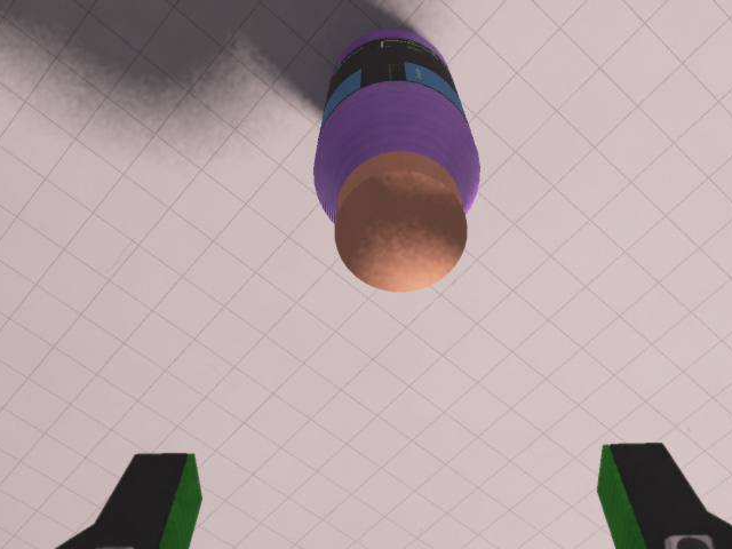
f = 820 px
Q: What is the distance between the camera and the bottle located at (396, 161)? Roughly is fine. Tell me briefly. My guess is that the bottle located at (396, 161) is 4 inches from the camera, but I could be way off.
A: Depth: 7 inches.
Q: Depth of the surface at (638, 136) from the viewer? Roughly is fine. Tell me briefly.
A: Looks like 12 inches.
